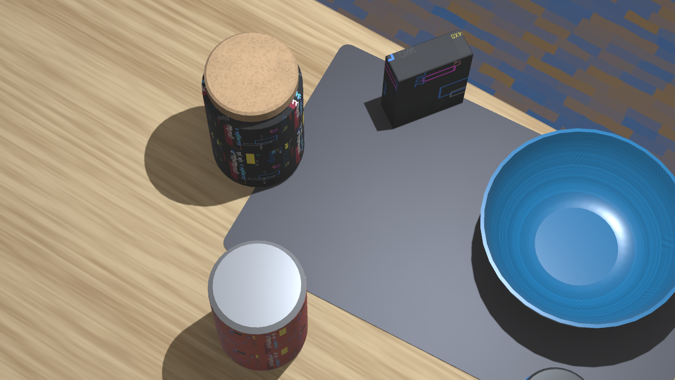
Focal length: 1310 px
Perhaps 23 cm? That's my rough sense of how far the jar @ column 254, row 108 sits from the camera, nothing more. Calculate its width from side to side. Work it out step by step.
Depth ≈ 102.8 cm
Edges: (206, 113), (303, 105)
Apparent size = √((303 - 206)² + (113 - 105)²) = 97 px
True size = depth × apparent size / focal length = 102.8 × 97 / 1310 = 7.6 cm
